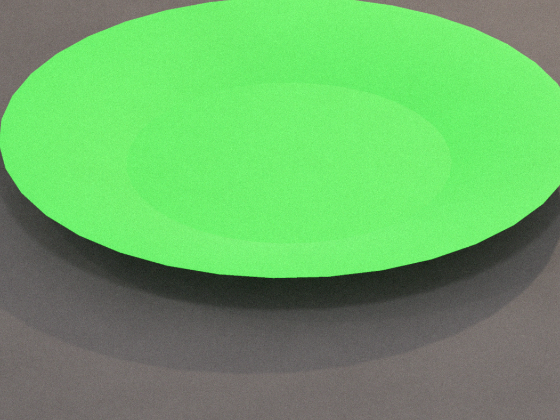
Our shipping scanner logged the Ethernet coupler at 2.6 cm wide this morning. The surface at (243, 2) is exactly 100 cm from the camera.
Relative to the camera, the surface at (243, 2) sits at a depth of 100 cm.
